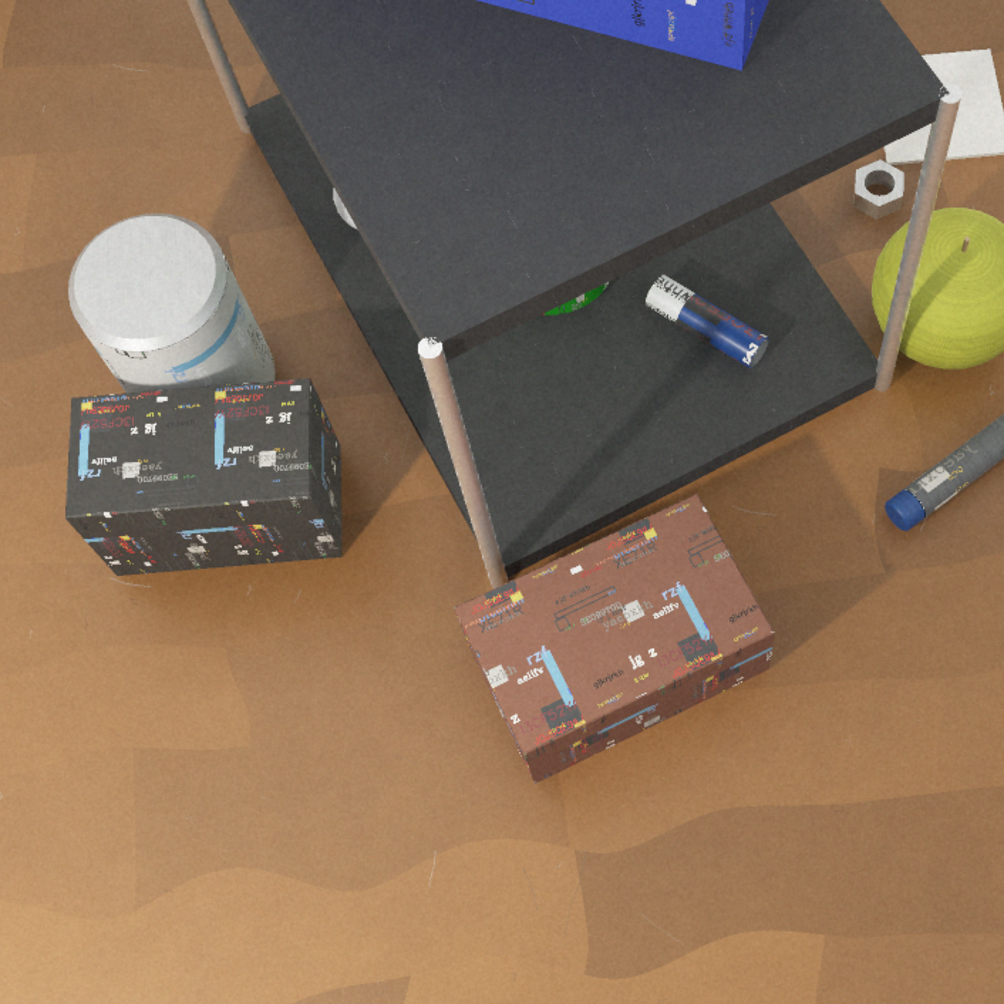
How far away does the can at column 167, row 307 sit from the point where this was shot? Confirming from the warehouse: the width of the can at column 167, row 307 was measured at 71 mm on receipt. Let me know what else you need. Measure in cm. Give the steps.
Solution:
Actual size ≈ 7.1 cm (given)
Edge pixels: (95, 349), (236, 281)
Size in the image = sqrt((236 - 95)^2 + (349 - 281)^2) = 157 px
Focal length ≈ 1700 px
Distance from the camera = focal length * actual size / size in the image = 1700 * 7.1 / 157 = 76.9 cm
